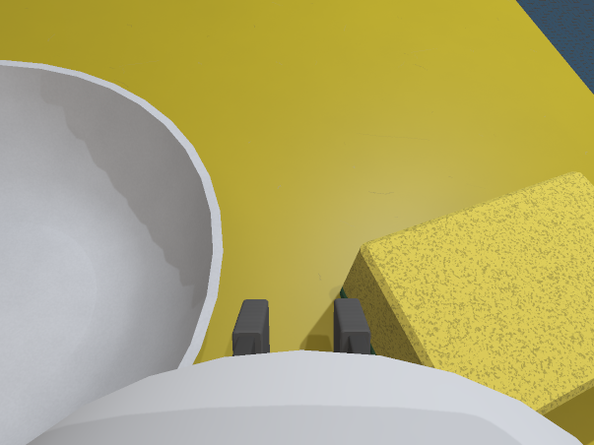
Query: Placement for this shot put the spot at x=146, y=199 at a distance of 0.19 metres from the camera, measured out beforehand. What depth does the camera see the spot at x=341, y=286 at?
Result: That's 0.2 metres.
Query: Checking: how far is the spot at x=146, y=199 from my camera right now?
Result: From what you told me, 0.19 metres.
